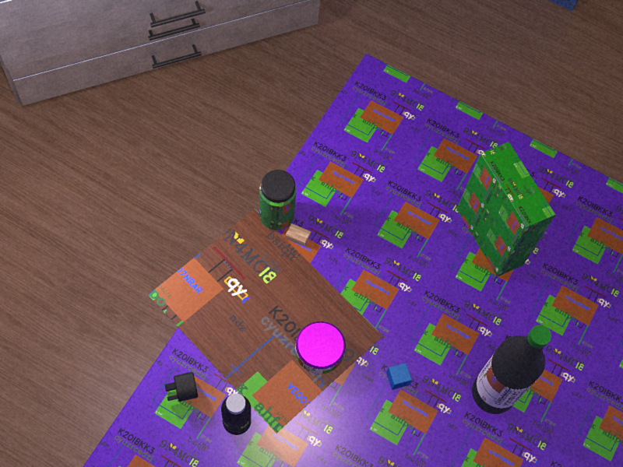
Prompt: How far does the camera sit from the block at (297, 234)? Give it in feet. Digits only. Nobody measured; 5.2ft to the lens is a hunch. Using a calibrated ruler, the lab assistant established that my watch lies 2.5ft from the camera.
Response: 5.7

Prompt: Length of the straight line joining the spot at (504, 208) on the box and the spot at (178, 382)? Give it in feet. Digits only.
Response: 2

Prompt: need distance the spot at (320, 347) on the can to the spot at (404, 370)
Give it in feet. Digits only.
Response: 0.5

